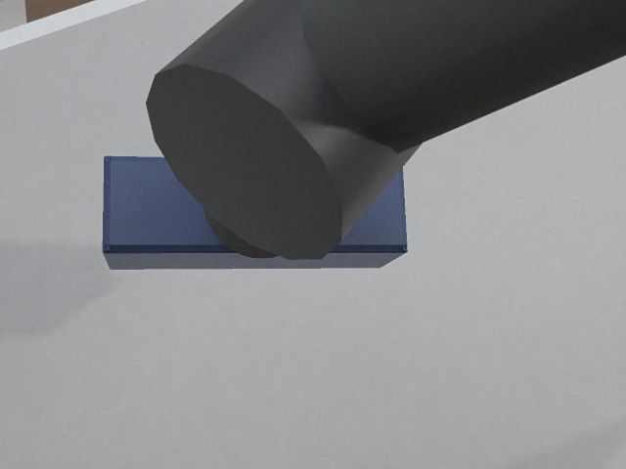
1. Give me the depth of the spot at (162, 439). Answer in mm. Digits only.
664
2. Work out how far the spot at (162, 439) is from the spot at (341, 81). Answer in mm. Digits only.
542
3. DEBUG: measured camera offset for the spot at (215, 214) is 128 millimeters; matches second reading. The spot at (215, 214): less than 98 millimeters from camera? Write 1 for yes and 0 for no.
0
